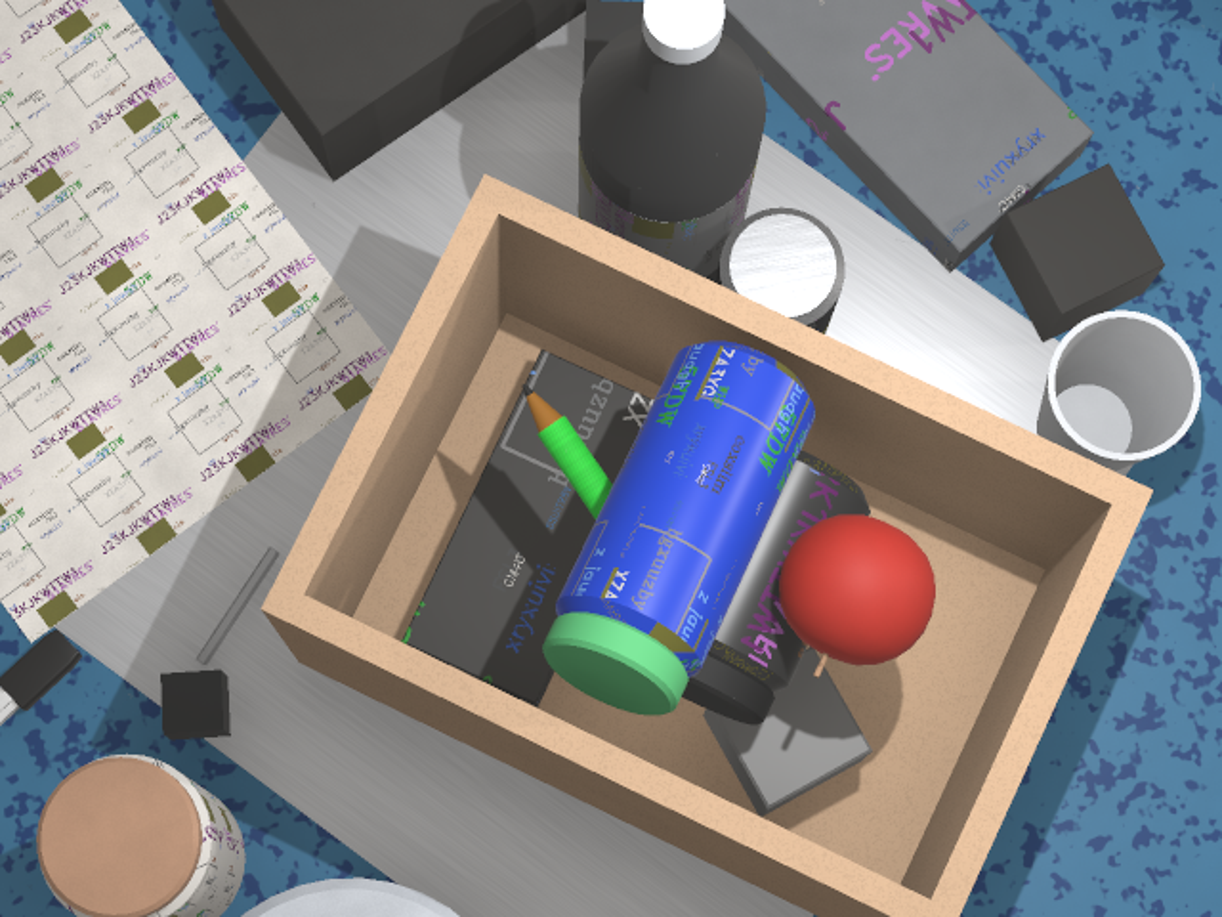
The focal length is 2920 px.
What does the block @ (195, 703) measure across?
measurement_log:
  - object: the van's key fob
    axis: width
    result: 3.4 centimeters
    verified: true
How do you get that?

Distance from the camera ≈ 129.6 cm
Edge pixels: (163, 706), (228, 703)
Size in the image = √((228 - 163)² + (706 - 703)²) = 65 px
True size = distance from the camera × size in the image / focal length = 129.6 × 65 / 2920 = 2.9 cm
